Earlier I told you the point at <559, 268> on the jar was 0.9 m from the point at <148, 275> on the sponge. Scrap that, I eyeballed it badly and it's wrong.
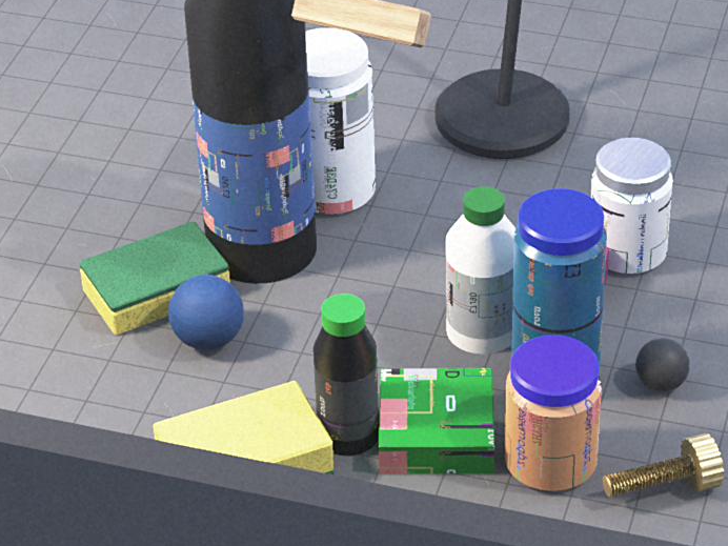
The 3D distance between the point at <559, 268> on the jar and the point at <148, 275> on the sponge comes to 0.3 m.
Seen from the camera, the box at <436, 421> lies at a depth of 1.6 m.
